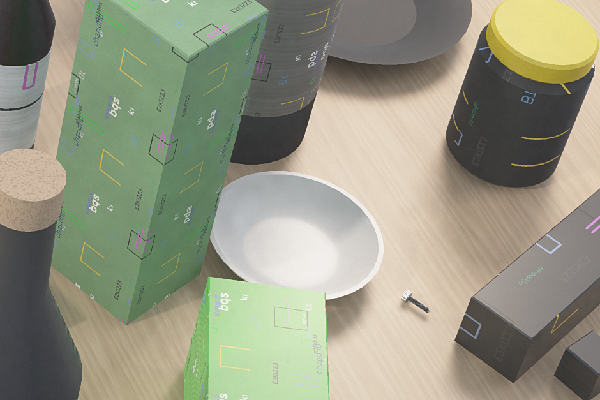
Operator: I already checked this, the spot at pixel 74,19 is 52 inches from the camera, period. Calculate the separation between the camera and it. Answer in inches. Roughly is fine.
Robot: 52 inches.
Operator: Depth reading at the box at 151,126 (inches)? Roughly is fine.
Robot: About 42 inches.
